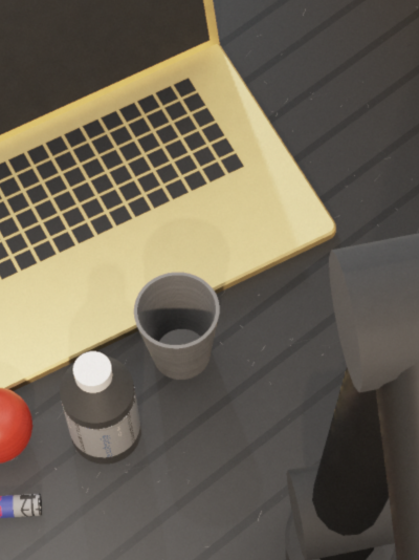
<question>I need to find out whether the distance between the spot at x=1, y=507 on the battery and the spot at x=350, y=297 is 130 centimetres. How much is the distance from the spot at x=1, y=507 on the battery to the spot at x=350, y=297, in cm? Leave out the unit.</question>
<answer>70.6</answer>
